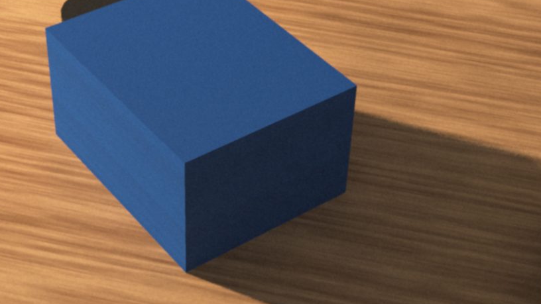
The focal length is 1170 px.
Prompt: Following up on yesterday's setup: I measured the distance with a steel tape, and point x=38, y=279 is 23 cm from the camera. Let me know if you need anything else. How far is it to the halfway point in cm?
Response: 11.5 cm

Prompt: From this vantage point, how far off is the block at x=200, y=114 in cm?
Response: 22.5 cm

